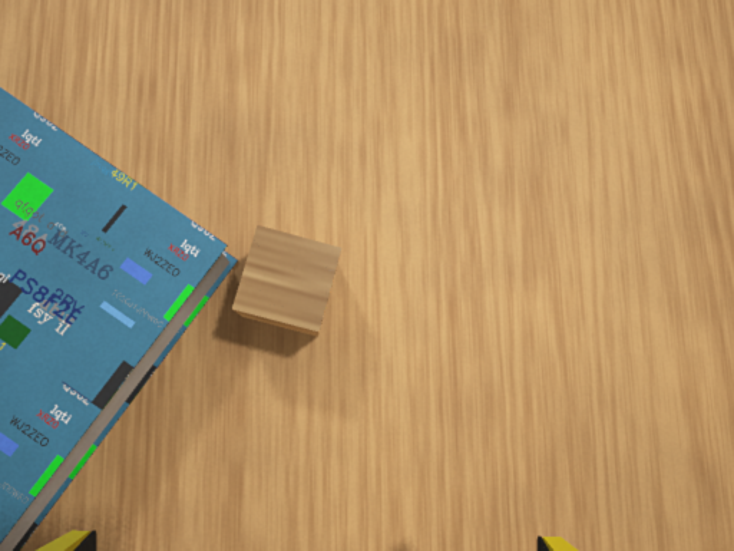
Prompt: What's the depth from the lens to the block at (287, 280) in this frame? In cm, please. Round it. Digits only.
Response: 15

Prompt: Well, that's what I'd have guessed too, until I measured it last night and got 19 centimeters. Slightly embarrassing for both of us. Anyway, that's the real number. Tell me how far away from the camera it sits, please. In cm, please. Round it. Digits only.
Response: 19

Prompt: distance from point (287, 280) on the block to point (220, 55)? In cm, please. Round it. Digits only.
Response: 11

